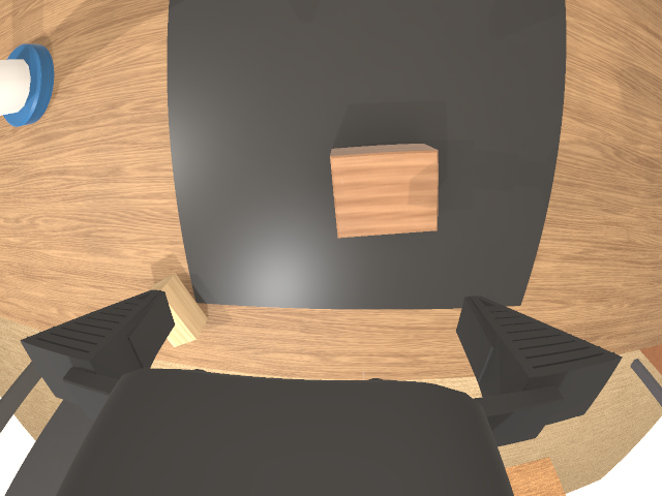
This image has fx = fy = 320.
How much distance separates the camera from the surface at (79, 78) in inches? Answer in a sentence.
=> The camera is 8.3 inches from the surface at (79, 78).
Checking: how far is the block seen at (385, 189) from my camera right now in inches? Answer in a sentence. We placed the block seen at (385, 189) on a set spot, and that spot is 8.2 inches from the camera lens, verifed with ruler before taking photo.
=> It's 8.2 inches away.
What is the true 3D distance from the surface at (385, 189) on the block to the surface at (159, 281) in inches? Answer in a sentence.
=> It comes to 9.5 inches.
